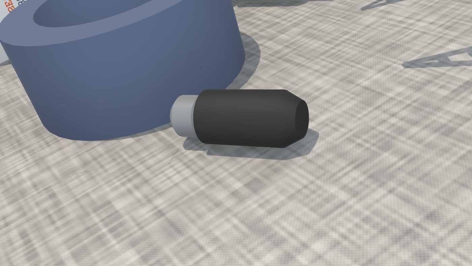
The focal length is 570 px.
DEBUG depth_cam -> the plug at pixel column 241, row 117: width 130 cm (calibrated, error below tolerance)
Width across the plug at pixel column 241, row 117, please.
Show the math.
130 cm can't be right, so I'll go by the picture.
Depth ~ 21.2 cm
Edge pixels: (239, 89), (239, 145)
Size in the image = 145 - 89 = 56 px
Real size = depth * size in the image / focal length = 21.2 * 56 / 570 = 2.1 cm
